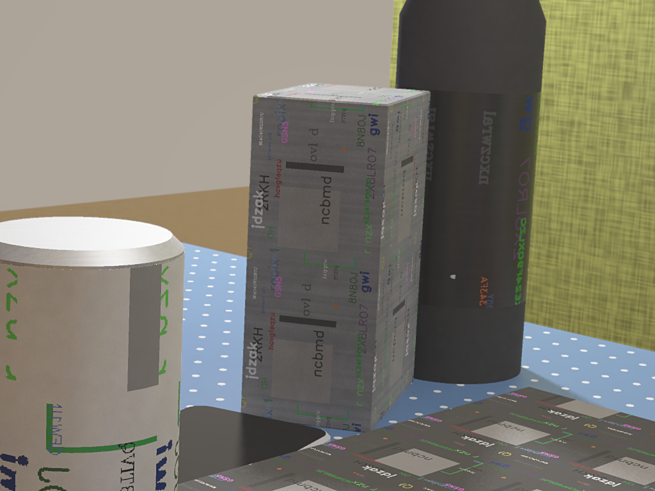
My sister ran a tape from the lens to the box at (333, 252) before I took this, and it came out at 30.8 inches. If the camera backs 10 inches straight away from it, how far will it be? 40.8 inches
